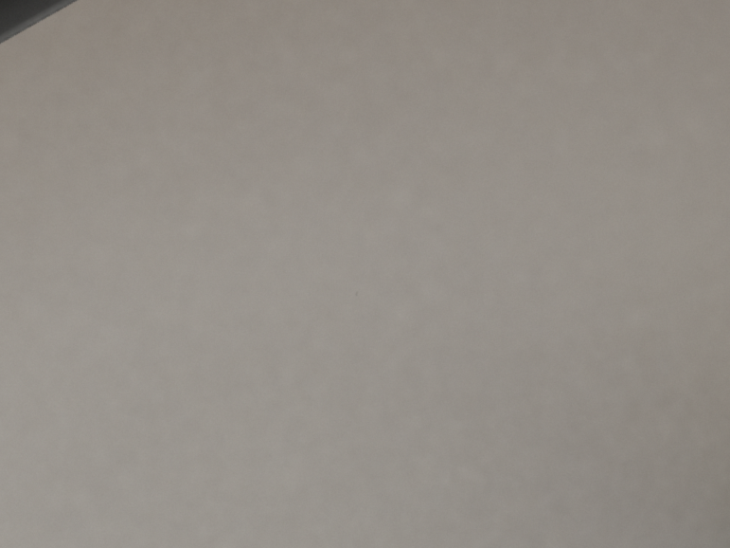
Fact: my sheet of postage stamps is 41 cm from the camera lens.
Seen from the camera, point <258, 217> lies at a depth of 74 cm.
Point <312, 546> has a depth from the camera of 66 cm.
